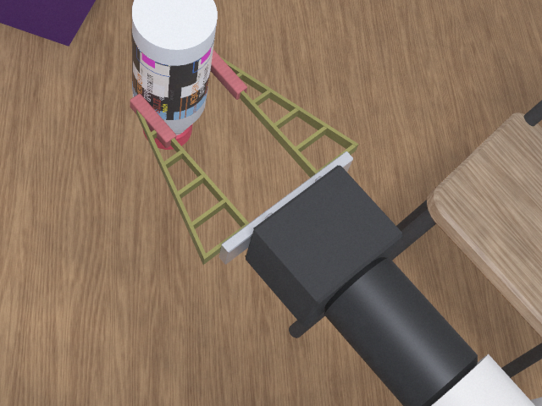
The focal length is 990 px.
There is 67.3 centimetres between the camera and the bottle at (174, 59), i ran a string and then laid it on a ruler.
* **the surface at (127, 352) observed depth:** 229.6 centimetres
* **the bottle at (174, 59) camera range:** 67.3 centimetres
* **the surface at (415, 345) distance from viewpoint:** 66 centimetres
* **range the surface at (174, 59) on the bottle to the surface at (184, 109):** 7.5 centimetres
